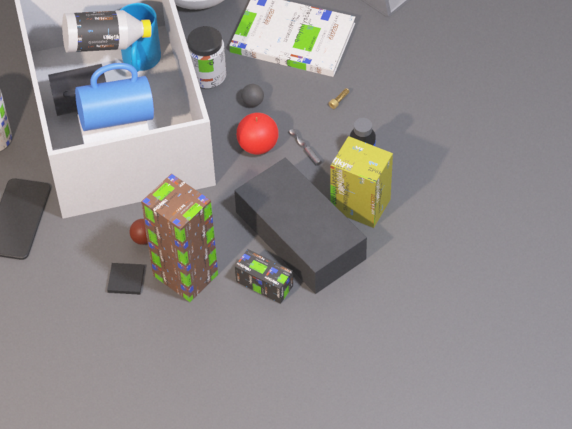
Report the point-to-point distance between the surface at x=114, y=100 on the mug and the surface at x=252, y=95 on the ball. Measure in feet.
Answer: 0.9
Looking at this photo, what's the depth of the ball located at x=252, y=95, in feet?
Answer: 9.2
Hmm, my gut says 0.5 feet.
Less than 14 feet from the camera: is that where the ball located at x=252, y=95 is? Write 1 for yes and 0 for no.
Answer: 1
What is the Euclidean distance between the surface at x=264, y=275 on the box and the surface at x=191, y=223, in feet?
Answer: 0.6
